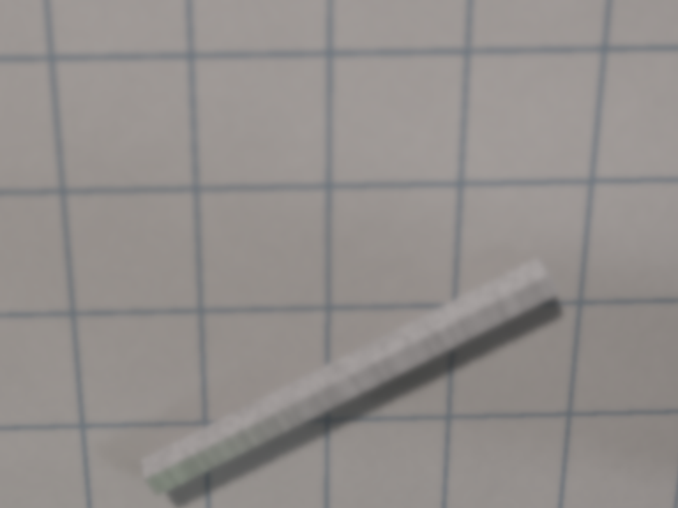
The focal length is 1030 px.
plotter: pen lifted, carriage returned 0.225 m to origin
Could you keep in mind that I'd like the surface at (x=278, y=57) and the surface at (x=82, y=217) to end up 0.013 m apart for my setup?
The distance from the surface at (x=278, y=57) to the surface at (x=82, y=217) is 0.024 m.
